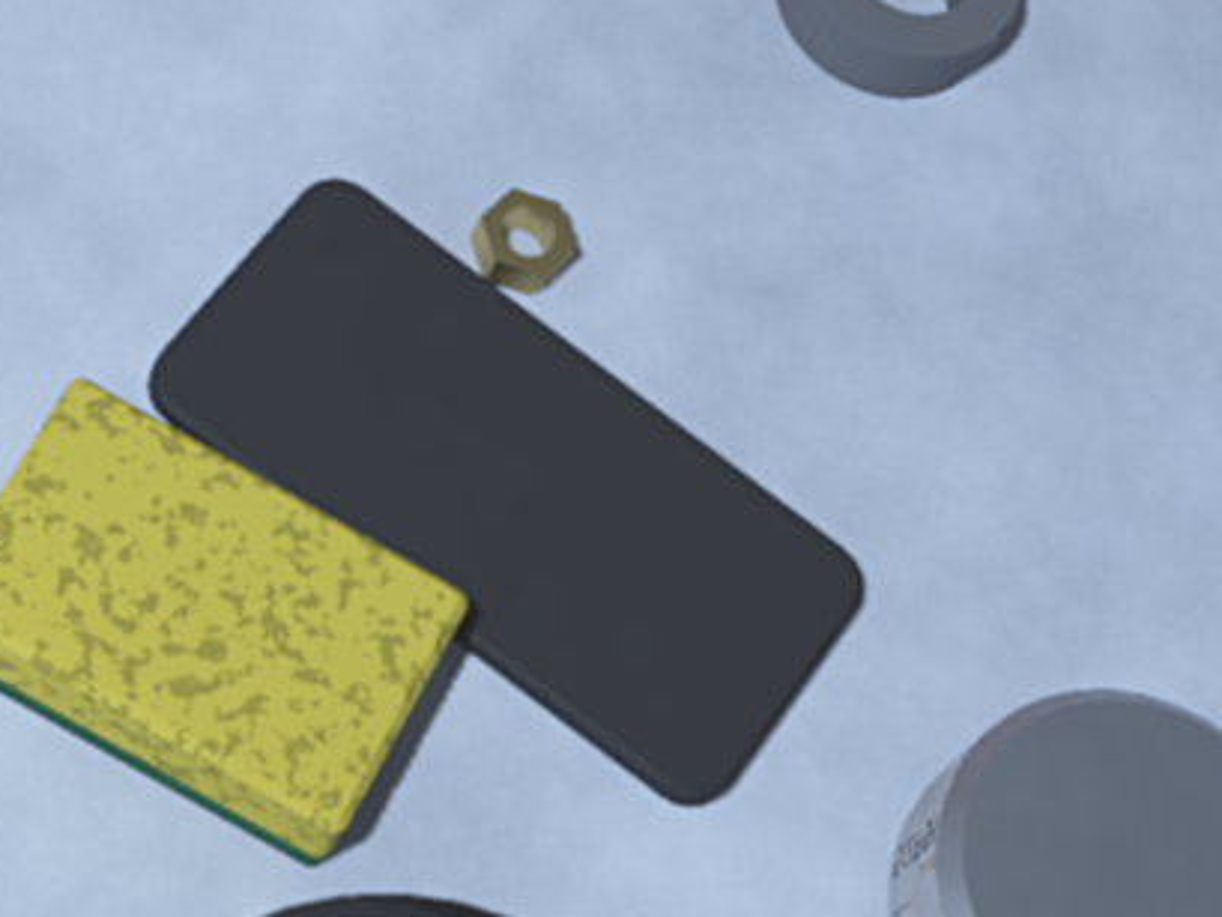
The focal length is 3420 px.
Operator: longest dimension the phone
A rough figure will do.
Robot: 0.15 metres
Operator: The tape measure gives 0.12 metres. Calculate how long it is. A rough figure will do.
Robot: 0.12 metres
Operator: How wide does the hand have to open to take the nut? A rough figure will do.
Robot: 0.02 metres
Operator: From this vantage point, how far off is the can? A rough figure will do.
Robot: 0.55 metres
